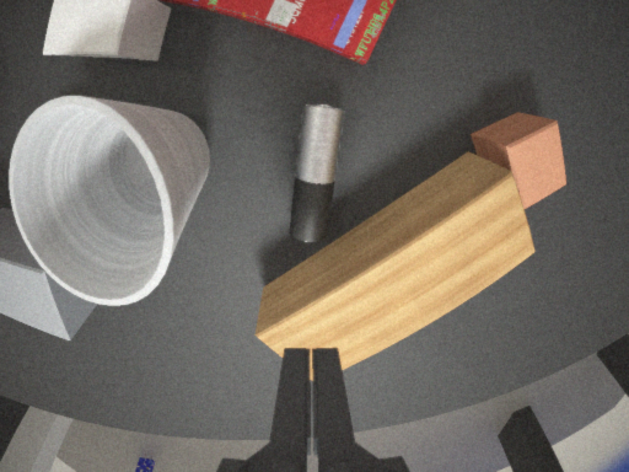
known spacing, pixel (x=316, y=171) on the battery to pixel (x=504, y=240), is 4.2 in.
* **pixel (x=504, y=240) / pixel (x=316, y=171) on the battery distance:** 4.2 in
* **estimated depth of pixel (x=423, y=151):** 6.6 in
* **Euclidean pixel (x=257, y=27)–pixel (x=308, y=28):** 1.2 in
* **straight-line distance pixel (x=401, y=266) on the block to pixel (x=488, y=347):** 7.6 in
